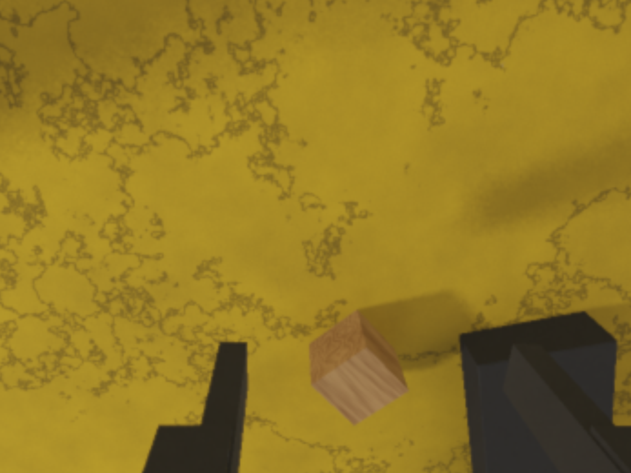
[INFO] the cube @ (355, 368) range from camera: 22.9 cm
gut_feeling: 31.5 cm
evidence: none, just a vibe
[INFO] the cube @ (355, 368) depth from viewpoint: 22.9 cm
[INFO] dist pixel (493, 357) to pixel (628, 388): 11.1 cm
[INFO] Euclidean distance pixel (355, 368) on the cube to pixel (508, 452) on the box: 11 cm
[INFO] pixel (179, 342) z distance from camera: 26.1 cm
